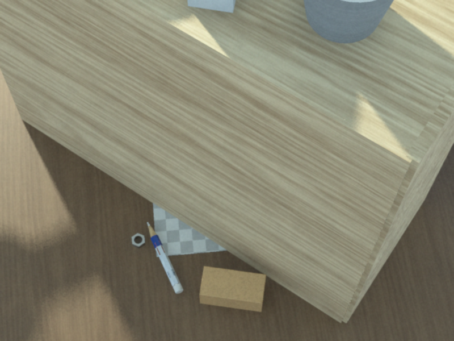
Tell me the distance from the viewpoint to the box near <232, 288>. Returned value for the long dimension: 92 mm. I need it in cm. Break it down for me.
Actual size = 9.2 cm (given)
Endpoints: (201, 284), (263, 293)
Apparent size = √((263 − 201)² + (293 − 284)²) = 63 px
Focal length ≈ 920 px
Distance from the camera = focal length × actual size / apparent size = 920 × 9.2 / 63 = 134.3 cm
